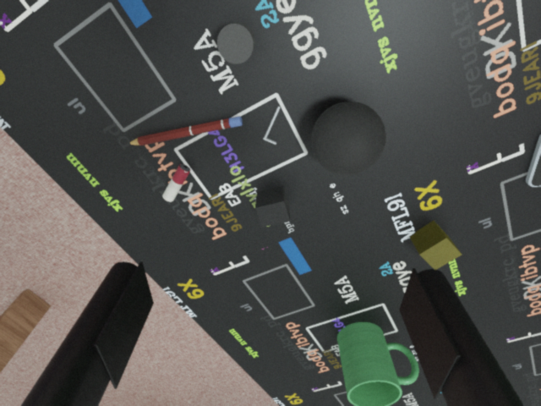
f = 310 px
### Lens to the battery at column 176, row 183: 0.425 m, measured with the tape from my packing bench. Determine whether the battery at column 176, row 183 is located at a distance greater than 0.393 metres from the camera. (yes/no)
Yes.

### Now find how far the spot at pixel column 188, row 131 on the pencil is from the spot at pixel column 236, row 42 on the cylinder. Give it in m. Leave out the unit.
0.124

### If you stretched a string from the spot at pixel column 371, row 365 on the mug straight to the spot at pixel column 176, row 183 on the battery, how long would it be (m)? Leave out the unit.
0.429

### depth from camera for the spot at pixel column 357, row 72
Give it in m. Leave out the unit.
0.362

